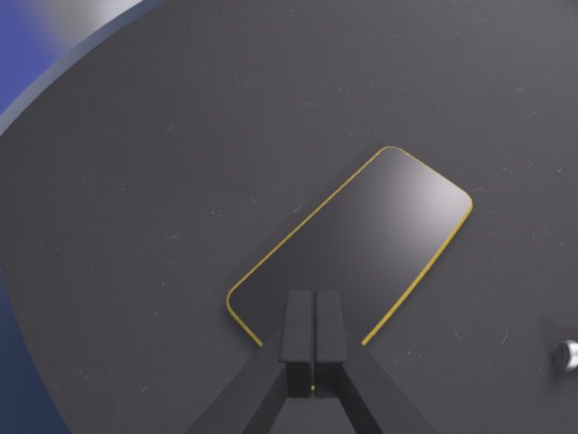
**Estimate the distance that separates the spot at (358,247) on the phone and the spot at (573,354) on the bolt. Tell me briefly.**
149 millimeters

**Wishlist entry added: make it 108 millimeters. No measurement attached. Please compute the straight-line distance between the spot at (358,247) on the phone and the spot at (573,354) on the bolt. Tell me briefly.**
149 millimeters

